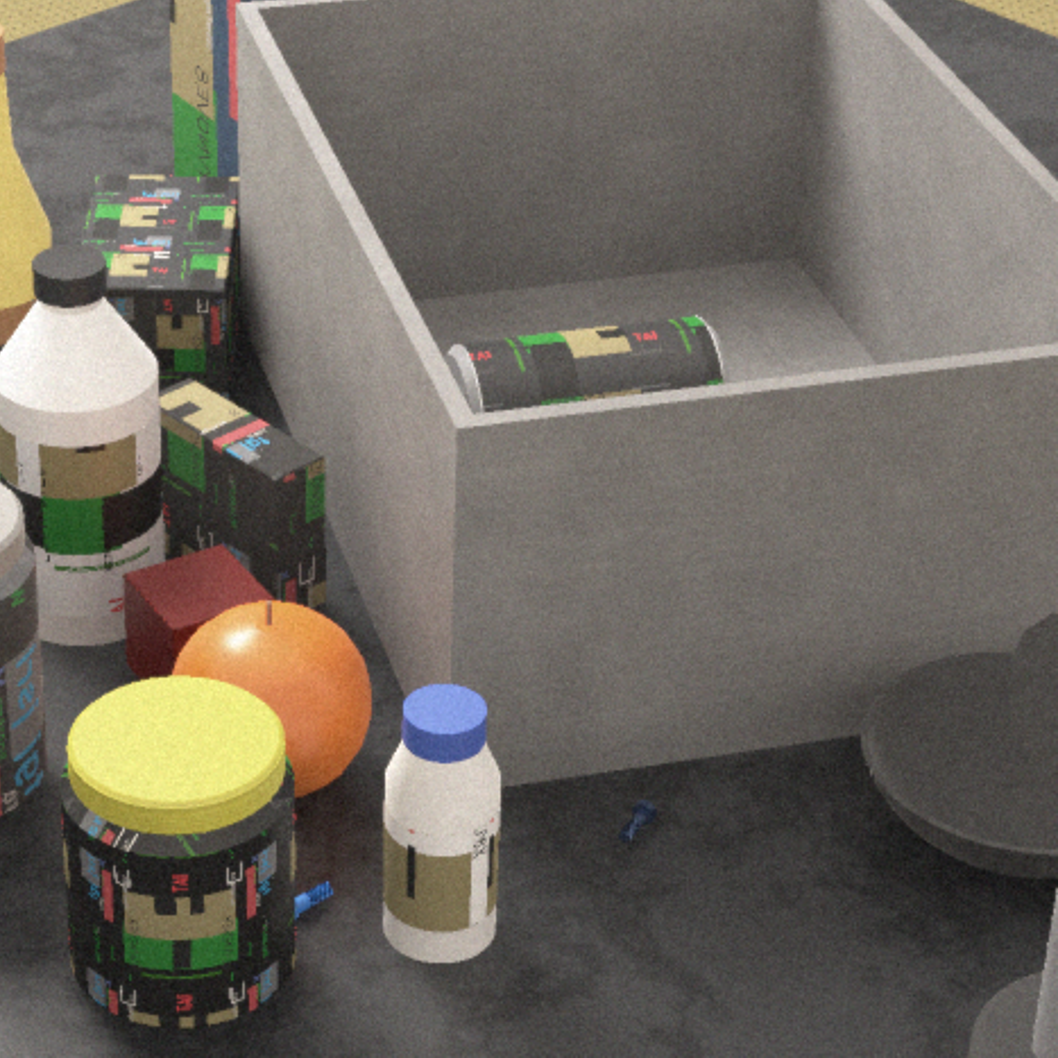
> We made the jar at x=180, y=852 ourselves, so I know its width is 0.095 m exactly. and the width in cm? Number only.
9.5
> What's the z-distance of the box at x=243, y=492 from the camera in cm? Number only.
153
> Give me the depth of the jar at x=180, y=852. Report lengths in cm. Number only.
124.1
